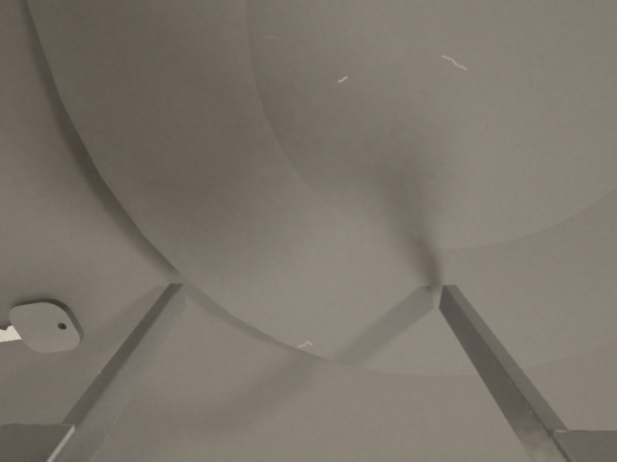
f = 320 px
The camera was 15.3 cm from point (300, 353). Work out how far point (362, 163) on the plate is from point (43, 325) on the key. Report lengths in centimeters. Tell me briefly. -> Between point (362, 163) on the plate and point (43, 325) on the key, the distance is 15.7 centimeters.
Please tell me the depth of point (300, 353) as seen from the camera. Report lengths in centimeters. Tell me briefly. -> The depth of point (300, 353) is 15.3 centimeters.
